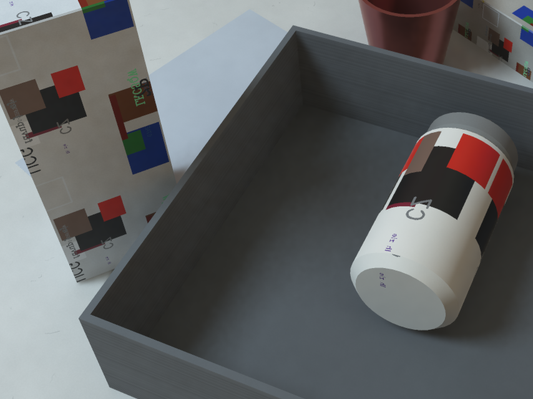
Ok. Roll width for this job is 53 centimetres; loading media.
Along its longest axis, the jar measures 14 centimetres.
